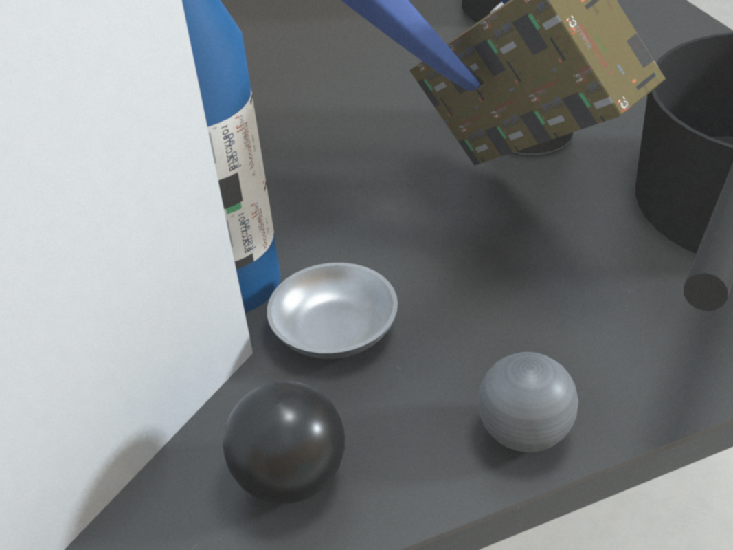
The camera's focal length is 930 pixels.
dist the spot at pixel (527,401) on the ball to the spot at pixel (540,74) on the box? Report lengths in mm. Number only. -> 195
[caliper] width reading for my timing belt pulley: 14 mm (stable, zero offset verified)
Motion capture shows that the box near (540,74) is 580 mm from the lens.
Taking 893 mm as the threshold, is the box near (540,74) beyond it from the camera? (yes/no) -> No.
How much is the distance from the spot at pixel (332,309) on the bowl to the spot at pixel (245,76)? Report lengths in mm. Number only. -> 179
